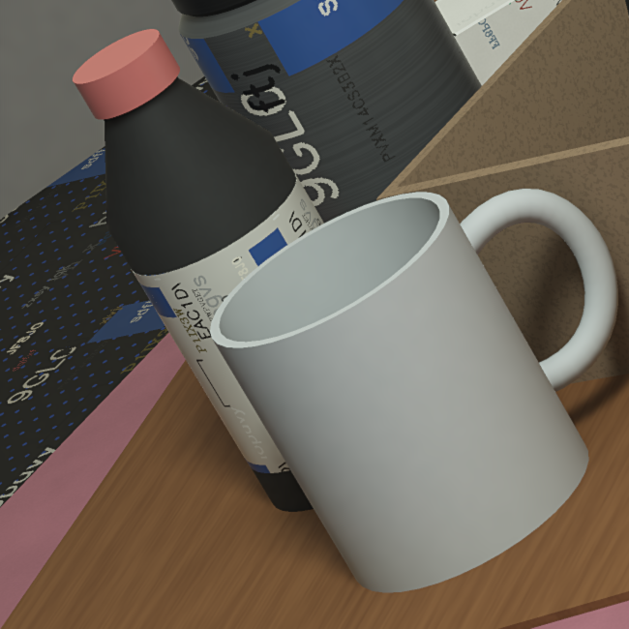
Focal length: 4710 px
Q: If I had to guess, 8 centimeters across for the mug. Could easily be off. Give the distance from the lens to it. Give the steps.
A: Actual size ≈ 11.5 cm
Edge pixels: (286, 463), (613, 267)
Size in pixels = √((613 - 286)² + (463 - 267)²) = 381 px
Depth = focal length · actual size / size in pixels = 4710 · 11.5 / 381 = 142.2 cm
